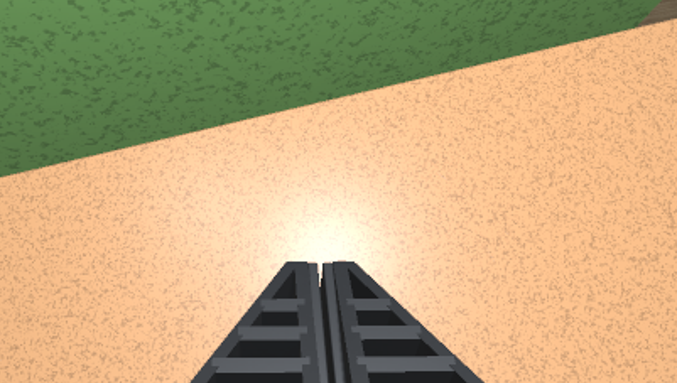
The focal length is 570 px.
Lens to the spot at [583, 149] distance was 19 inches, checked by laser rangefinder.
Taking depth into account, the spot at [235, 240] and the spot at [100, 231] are 4.1 inches apart.
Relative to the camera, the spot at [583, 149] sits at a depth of 19 inches.
